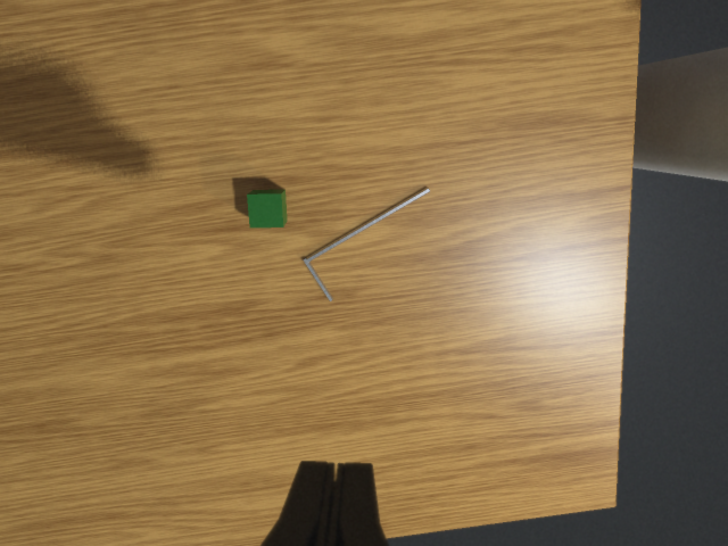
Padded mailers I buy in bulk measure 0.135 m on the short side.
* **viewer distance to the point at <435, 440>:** 0.317 m
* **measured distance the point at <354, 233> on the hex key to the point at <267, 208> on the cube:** 0.052 m
